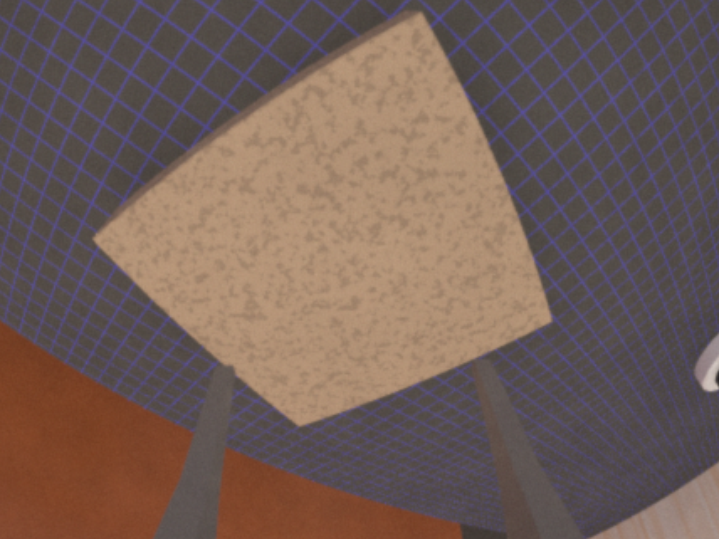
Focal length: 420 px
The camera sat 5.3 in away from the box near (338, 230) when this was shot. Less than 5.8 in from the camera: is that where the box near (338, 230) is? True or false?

True.

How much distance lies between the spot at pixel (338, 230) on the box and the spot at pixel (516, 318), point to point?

3.3 in

